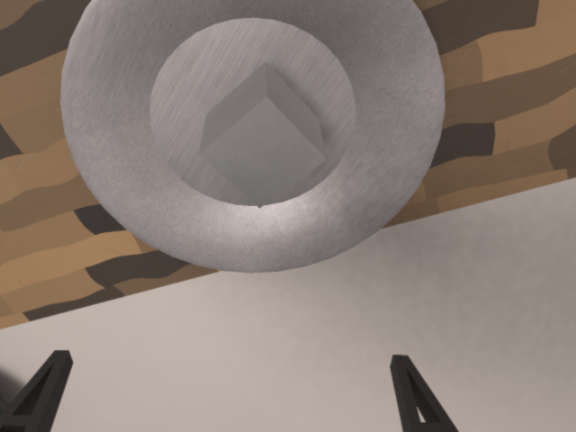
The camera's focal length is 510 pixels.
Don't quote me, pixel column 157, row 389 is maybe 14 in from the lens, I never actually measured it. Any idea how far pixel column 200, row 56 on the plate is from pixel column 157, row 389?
About 10.9 in.
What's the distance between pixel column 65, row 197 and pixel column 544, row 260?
It comes to 11.7 in.
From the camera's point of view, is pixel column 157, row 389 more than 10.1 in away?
Yep.
